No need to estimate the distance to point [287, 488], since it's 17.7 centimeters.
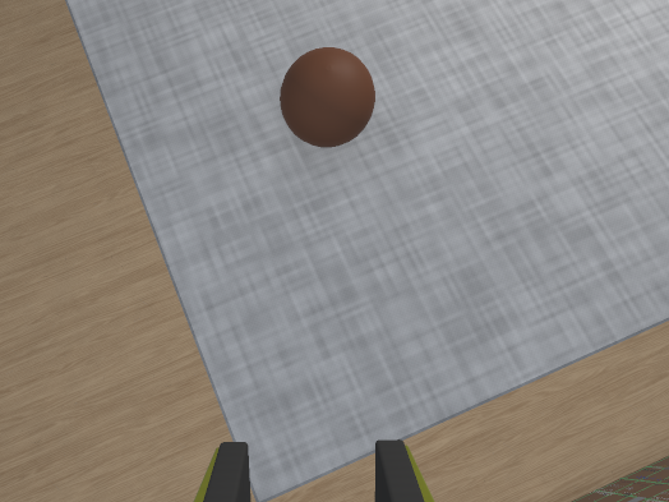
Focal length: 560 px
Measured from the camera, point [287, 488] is 17.7 centimeters away.
